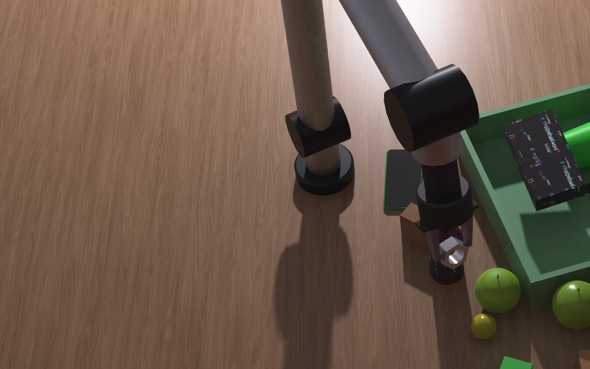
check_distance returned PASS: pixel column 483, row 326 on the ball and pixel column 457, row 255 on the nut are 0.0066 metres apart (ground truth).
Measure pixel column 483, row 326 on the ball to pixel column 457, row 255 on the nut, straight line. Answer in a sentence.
About 0.34 metres, going by the photo. Is 0.0066 metres a typo?
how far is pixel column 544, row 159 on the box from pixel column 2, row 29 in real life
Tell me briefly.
About 1.29 metres apart.
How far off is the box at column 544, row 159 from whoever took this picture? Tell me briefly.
Around 2.18 metres.
